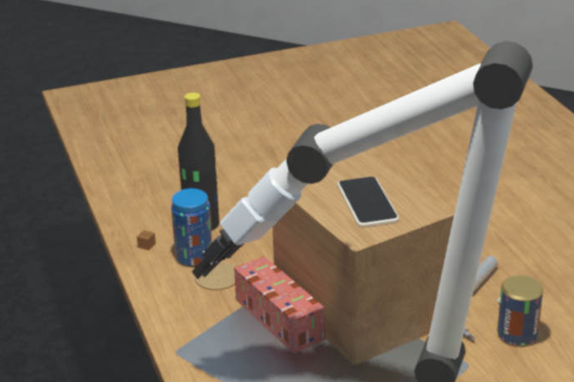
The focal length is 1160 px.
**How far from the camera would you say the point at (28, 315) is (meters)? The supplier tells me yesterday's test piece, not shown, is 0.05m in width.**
3.37m

